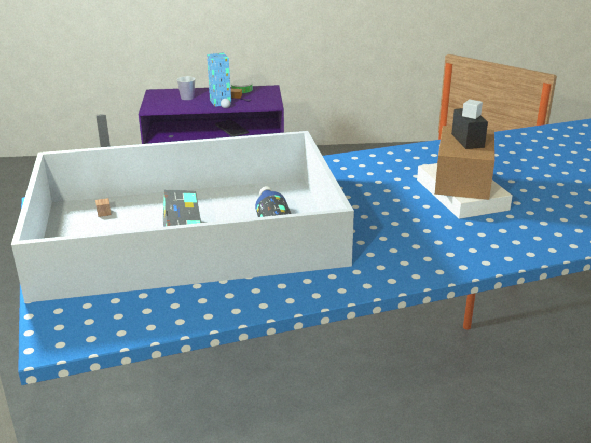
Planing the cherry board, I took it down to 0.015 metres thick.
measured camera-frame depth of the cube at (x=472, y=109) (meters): 1.51
